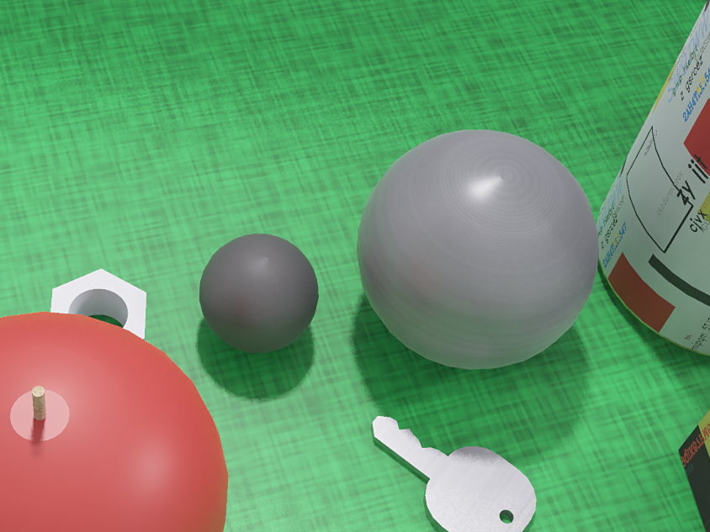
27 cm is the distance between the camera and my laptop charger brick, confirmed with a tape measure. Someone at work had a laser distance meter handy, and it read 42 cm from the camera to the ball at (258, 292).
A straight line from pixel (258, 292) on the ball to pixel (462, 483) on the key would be 8.9 cm long.
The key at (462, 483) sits 42.7 cm from the camera.
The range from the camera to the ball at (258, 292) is 42 cm.
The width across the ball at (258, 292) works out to 3.8 cm.
